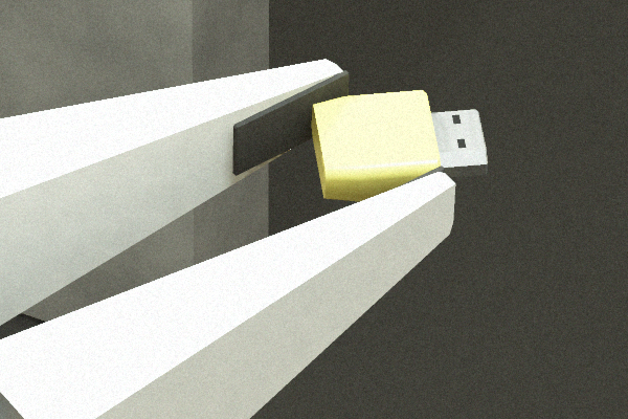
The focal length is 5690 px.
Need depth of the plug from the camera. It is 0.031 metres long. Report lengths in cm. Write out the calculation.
Real span = 3.1 cm (your figure)
Endpoints: (316, 155), (480, 124)
Span in the image = sqrt((480 - 316)^2 + (155 - 124)^2) = 167 px
Depth = focal length * real span / span in the image = 5690 * 3.1 / 167 = 105.6 cm
